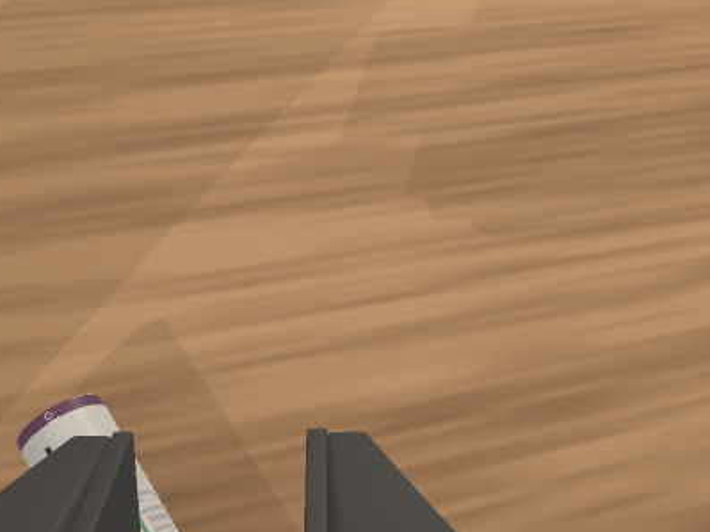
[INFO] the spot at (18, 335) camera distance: 6.5 in
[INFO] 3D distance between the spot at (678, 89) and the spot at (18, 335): 6.3 in
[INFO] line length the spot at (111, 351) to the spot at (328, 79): 3.1 in
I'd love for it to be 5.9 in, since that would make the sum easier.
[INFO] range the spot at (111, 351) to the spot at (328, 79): 3.1 in
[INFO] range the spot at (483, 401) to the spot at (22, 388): 3.2 in
